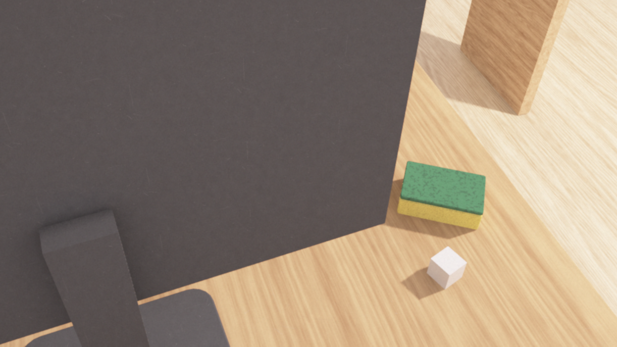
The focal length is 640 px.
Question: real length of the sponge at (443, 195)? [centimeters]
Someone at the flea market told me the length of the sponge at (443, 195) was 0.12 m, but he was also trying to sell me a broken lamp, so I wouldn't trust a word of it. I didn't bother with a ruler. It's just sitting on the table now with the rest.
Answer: 10.5

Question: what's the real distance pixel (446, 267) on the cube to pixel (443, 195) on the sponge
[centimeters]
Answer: 11.1

